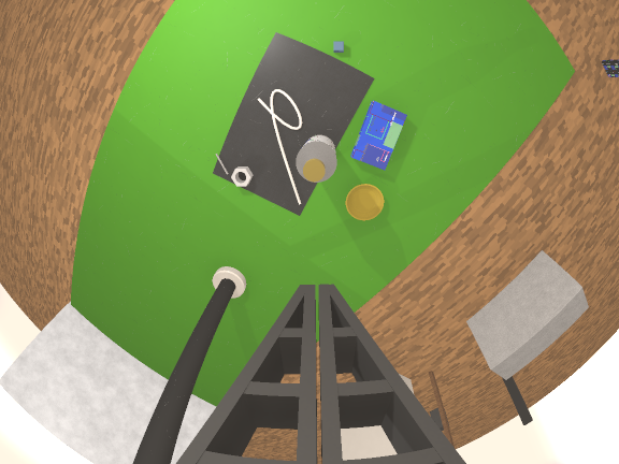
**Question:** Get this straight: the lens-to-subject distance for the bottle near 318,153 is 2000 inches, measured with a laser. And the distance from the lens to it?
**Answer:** That 2000 inches doesn't fit this picture. I'd estimate 15 inches.

